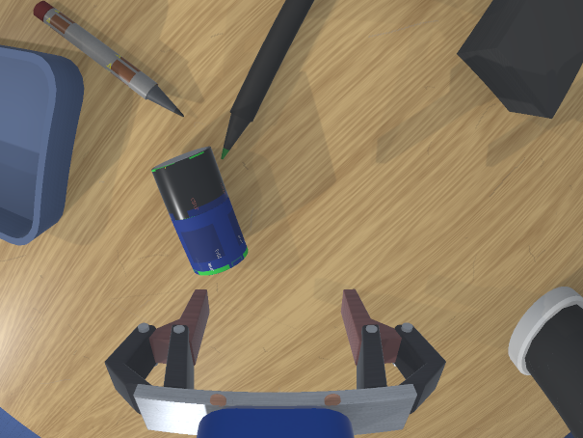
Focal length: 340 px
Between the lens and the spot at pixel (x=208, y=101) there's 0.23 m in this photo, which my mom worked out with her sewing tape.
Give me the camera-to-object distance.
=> 0.23 m
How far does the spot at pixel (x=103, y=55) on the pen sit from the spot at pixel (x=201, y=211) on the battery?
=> approx. 0.135 m
